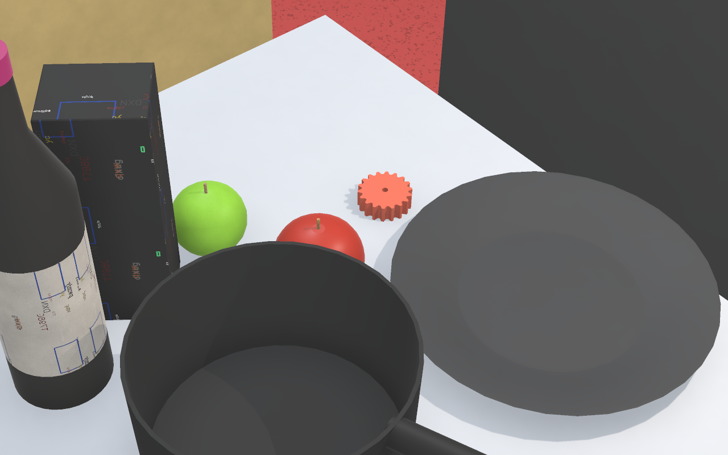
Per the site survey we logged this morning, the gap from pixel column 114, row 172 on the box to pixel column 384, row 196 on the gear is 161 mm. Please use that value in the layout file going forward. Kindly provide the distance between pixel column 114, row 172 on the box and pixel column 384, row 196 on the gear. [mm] 161 mm
